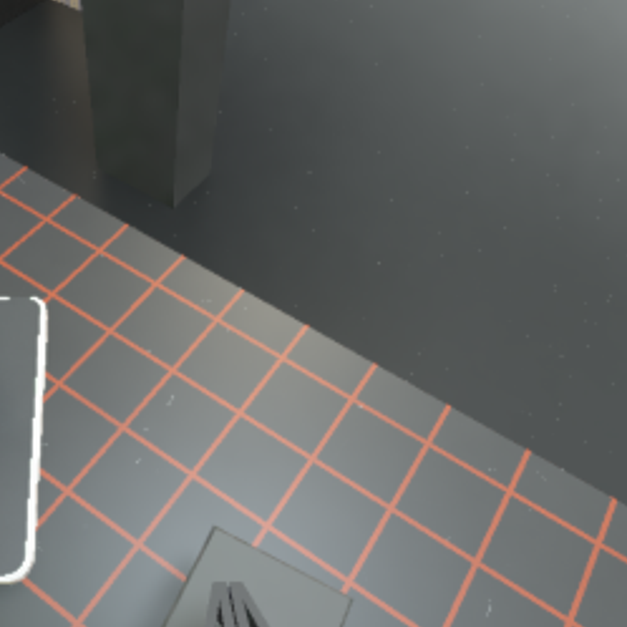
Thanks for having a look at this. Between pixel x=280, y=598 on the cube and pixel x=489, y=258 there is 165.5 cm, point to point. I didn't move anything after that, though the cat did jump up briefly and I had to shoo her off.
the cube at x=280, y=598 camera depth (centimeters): 15.8
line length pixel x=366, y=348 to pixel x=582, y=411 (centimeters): 52
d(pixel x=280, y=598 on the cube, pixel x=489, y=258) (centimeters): 165.5
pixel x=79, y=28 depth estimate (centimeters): 204.1
